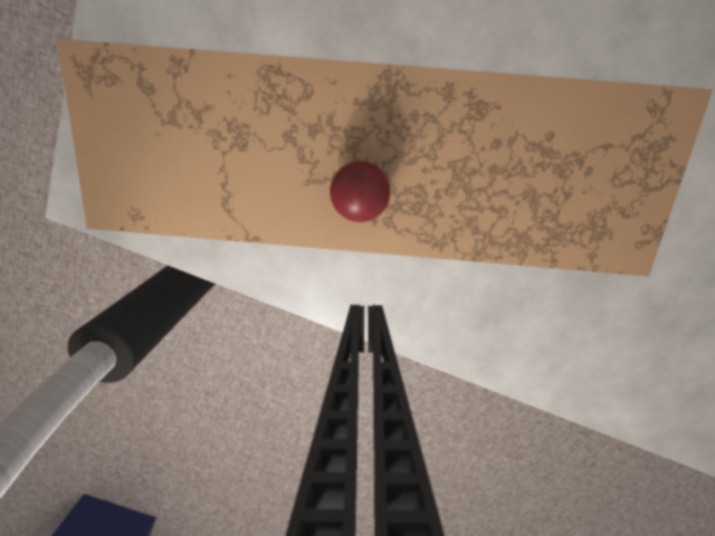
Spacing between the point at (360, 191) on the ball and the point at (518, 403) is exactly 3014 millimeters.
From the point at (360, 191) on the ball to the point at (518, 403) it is 3014 millimeters.
